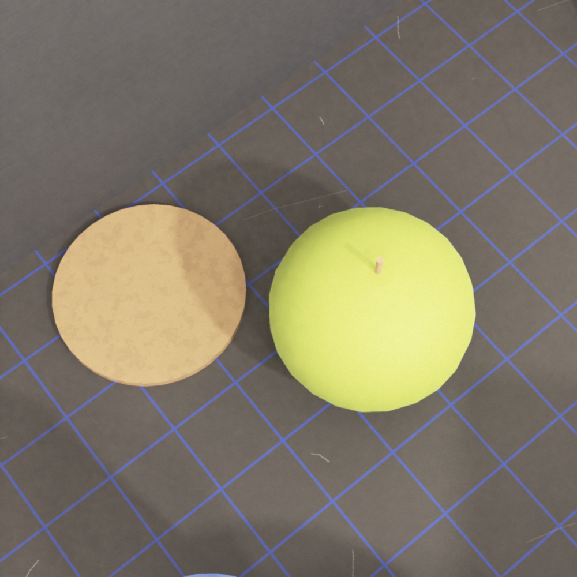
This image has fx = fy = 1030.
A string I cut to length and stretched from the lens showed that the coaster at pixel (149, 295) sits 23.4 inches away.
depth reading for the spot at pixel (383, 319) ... 19.3 inches
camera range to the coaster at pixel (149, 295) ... 23.4 inches
